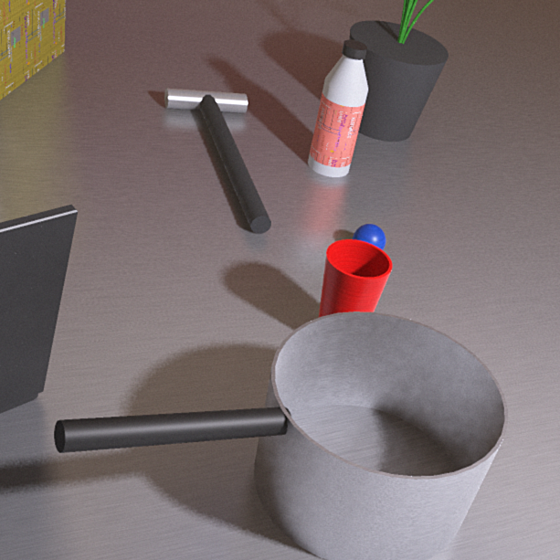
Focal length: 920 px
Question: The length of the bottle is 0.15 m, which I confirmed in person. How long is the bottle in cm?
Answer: 15

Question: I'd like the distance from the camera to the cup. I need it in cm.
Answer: 74.4

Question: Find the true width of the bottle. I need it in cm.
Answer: 4.6

